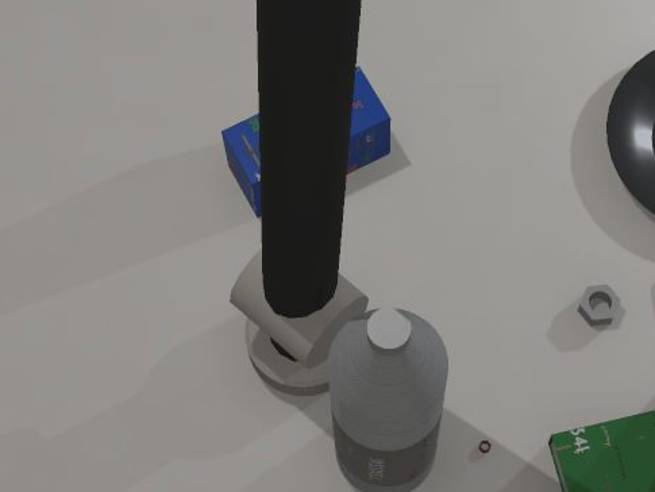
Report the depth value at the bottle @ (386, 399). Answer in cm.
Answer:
About 105.7 centimetres.
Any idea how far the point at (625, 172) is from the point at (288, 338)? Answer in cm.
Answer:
About 37.6 centimetres.
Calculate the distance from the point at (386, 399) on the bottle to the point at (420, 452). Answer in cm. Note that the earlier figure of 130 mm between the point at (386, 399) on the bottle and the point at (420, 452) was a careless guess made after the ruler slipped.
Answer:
About 13.8 centimetres.
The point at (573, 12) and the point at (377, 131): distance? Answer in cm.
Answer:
About 25.3 centimetres.
